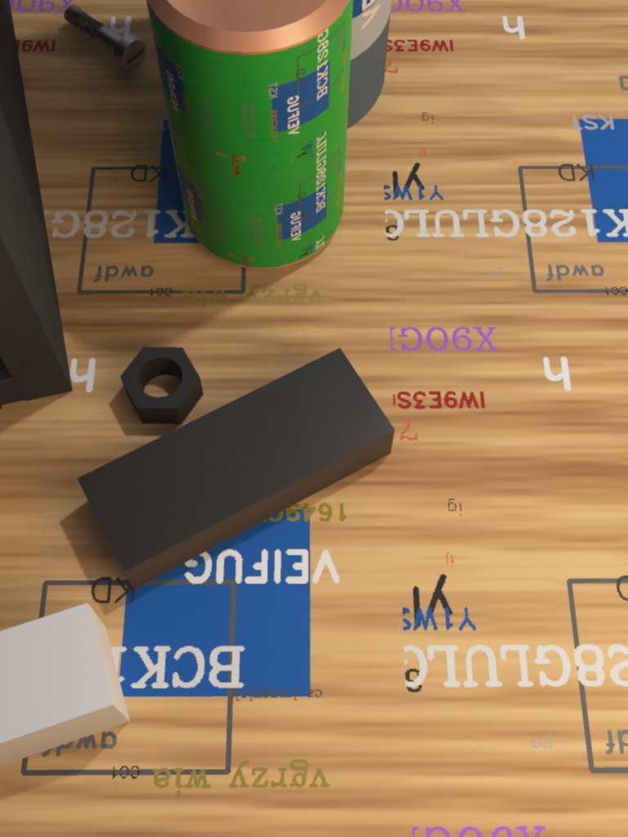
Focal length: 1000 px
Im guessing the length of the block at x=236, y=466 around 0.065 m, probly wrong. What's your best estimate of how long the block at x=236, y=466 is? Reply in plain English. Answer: About 0.105 m, I think.
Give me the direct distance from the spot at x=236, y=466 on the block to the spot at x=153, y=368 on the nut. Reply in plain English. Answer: roughly 0.059 m
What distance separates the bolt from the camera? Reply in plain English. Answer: Roughly 0.442 m.
